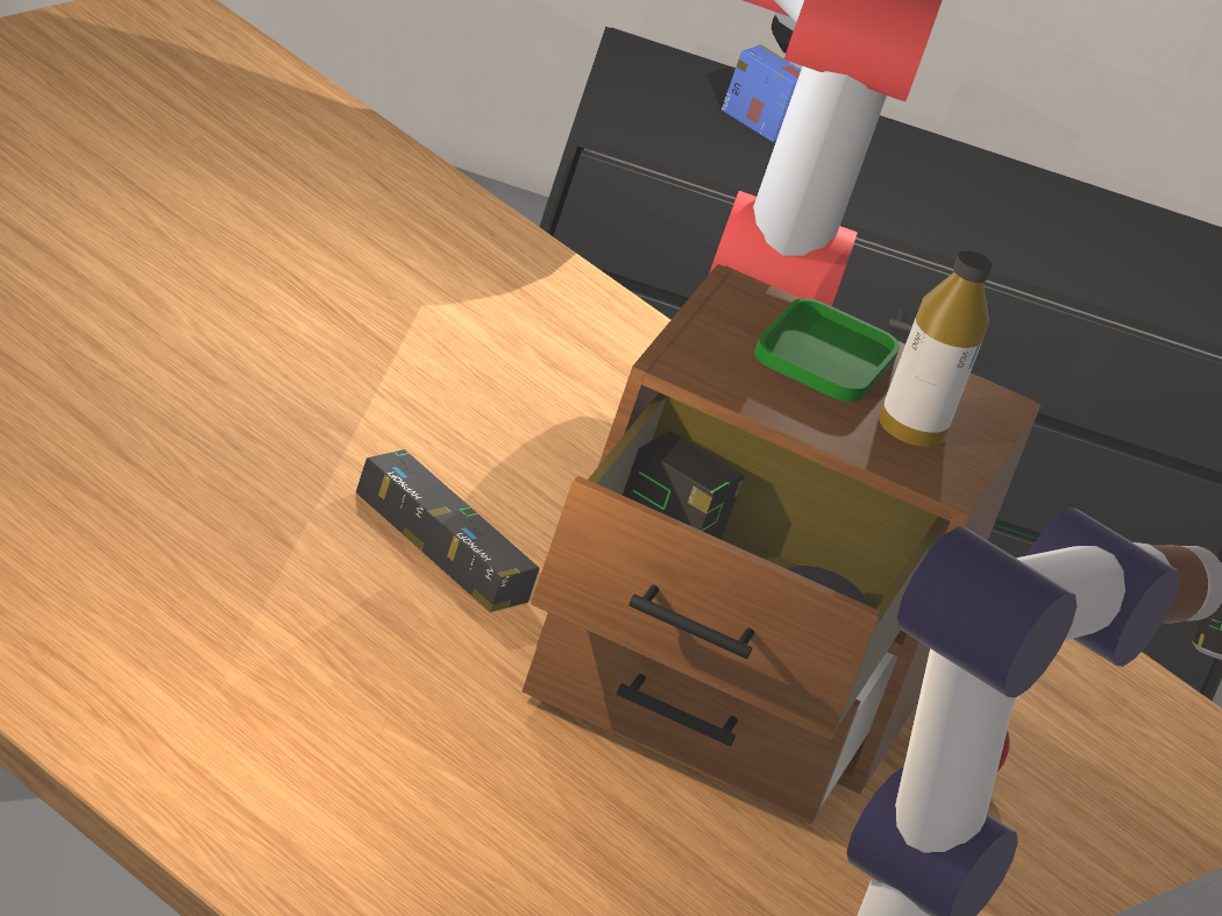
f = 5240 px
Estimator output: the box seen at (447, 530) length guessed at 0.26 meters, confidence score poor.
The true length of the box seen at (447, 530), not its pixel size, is 0.2 meters.
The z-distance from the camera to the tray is 4.57 meters.
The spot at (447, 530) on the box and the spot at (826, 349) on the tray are 0.38 meters apart.
